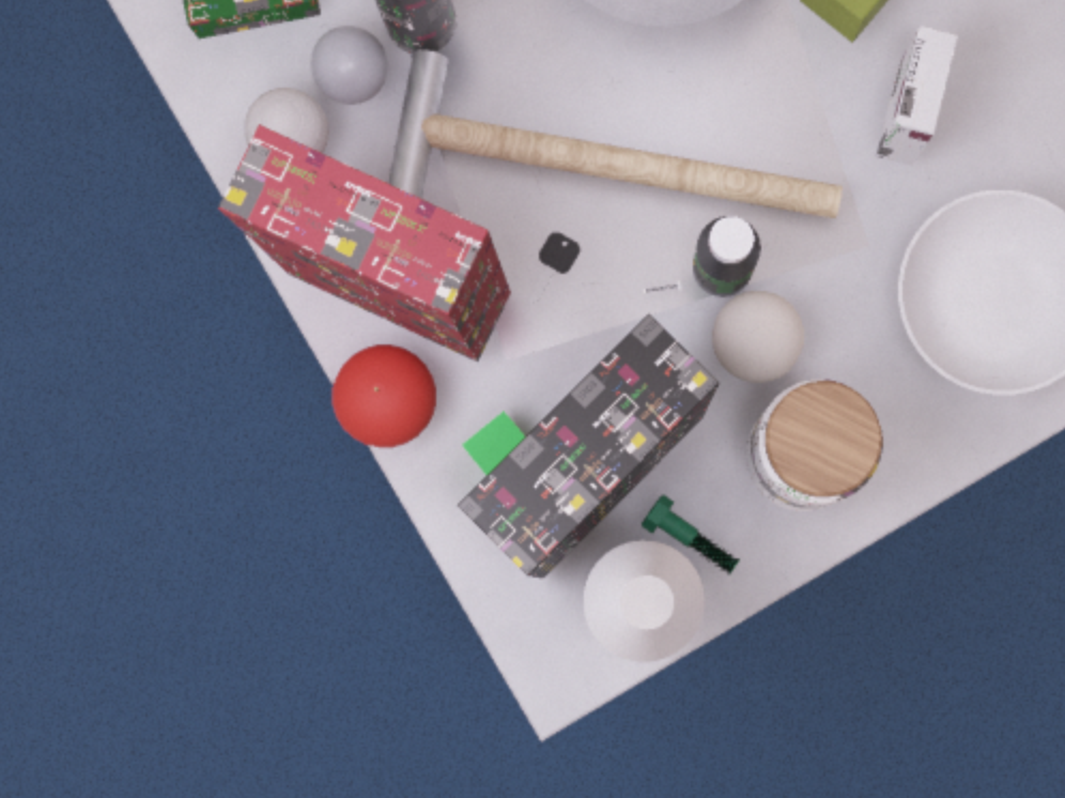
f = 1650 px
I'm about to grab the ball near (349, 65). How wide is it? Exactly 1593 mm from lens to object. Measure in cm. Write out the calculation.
Depth = 159.3 cm (as stated)
Edge pixels: (311, 65), (388, 65)
Size in the image = 388 − 311 = 77 px
Actual size = depth × size in the image / focal length = 159.3 × 77 / 1650 = 7.4 cm
